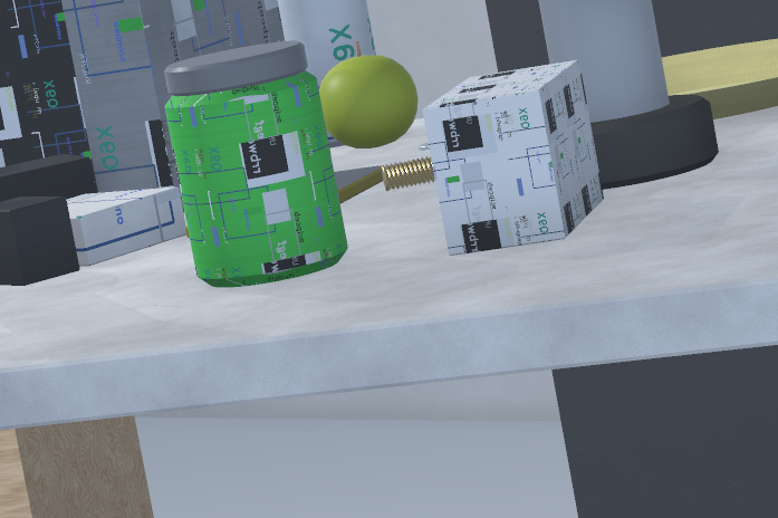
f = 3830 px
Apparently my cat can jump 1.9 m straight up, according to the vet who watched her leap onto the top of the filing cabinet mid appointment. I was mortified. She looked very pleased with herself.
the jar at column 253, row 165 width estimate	0.08 m
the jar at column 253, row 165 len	0.12 m
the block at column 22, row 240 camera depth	2.13 m
